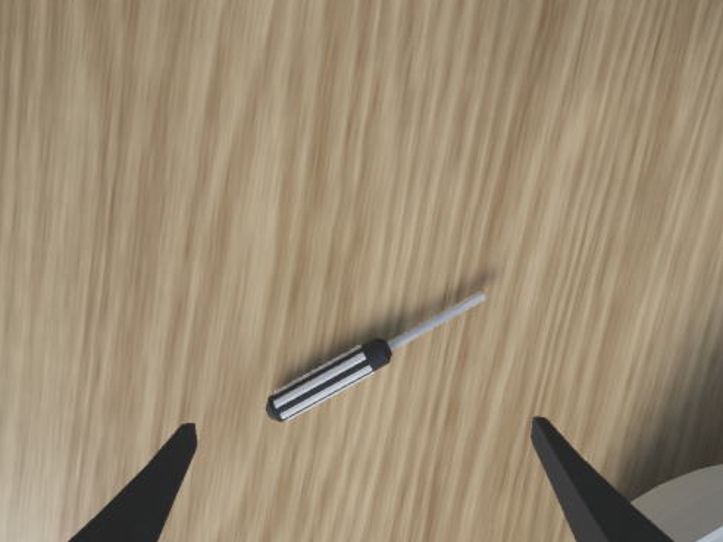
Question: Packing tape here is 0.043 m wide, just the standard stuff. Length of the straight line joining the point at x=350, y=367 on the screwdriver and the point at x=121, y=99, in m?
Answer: about 0.132 m

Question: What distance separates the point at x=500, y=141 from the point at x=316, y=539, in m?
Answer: about 0.187 m

